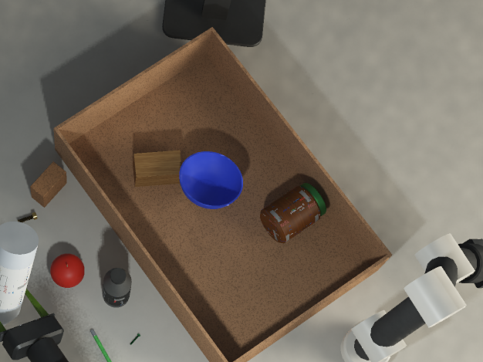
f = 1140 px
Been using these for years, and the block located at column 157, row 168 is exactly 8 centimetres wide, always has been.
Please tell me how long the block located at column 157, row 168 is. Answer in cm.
11 centimetres end to end.
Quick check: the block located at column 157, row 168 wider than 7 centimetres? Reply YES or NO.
YES
